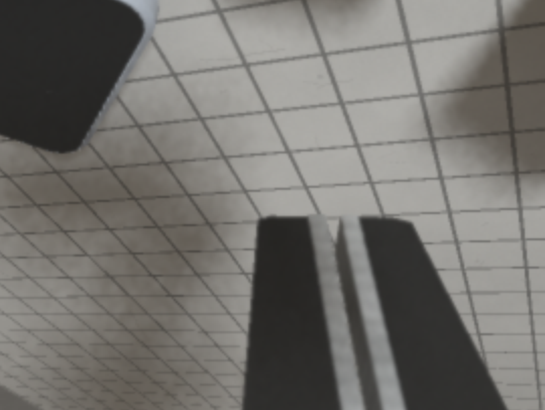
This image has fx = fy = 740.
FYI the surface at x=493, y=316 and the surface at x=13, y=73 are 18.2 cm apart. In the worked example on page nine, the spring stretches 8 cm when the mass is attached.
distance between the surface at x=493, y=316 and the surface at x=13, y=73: 18.2 cm.
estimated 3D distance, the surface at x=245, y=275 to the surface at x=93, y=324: 9.4 cm.
